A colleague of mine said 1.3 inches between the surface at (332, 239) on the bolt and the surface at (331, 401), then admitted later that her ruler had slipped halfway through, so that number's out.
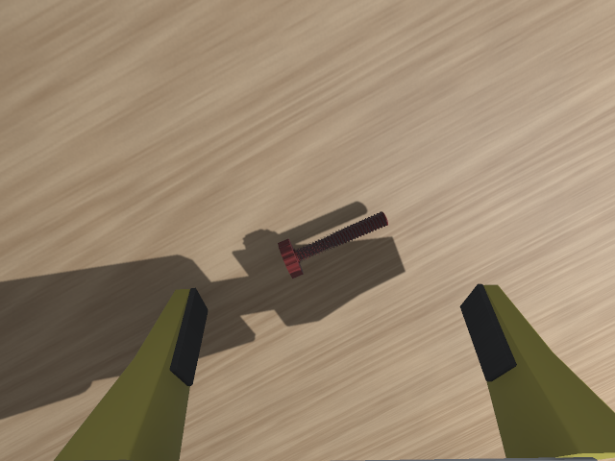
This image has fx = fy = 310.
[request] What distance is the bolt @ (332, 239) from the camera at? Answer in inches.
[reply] 4.5 inches
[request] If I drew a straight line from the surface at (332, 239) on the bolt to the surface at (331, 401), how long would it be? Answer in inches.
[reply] 4 inches
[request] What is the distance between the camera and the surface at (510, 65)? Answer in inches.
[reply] 4.3 inches
